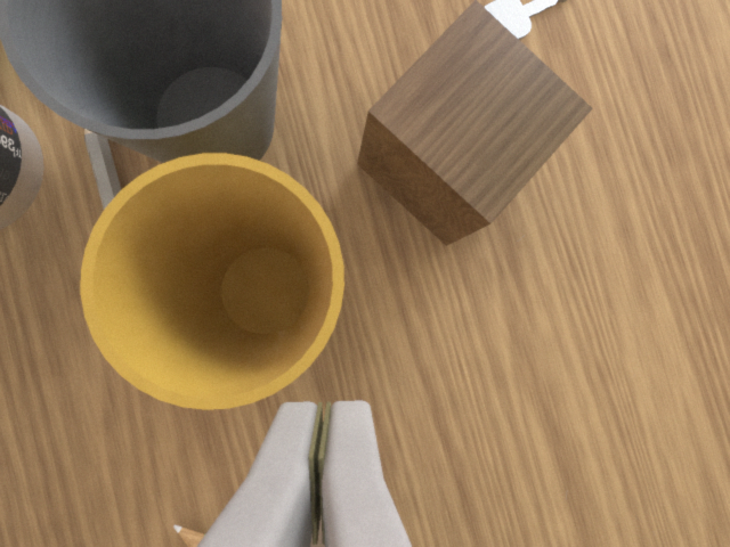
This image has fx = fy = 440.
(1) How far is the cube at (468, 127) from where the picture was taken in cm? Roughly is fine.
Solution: Depth: 16 centimetres.
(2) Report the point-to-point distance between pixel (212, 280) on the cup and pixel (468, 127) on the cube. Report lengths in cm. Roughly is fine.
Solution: The distance is about 12 centimetres.
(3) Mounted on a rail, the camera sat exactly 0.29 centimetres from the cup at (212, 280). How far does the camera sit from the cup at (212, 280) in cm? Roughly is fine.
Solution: About 19 centimetres, going by the photo. Is 0.29 centimetres a typo?
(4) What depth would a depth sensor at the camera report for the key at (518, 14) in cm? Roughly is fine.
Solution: About 23 centimetres from the camera.
